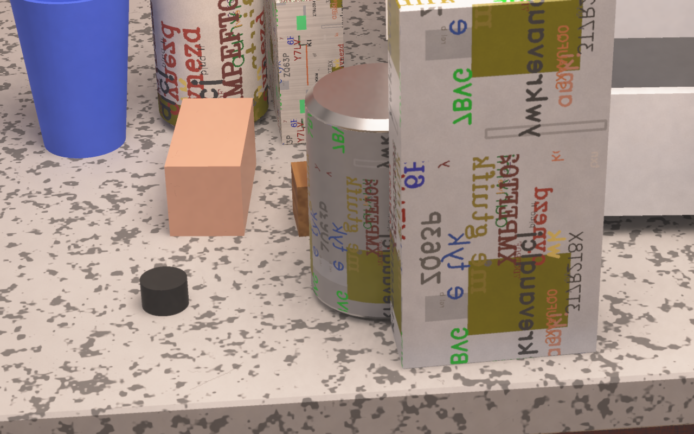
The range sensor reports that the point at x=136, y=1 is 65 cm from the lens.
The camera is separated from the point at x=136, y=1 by 65 cm.
